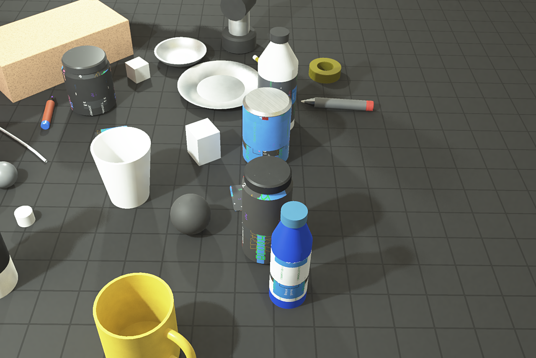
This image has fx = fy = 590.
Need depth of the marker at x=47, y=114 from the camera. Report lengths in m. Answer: 1 meter
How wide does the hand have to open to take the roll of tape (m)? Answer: 0.06 meters
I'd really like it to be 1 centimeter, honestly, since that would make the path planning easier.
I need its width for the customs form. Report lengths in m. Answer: 0.06 meters
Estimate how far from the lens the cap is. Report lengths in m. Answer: 0.819 meters
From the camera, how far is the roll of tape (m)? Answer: 1.103 meters
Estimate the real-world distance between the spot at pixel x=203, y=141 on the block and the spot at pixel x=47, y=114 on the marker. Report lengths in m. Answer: 0.294 meters
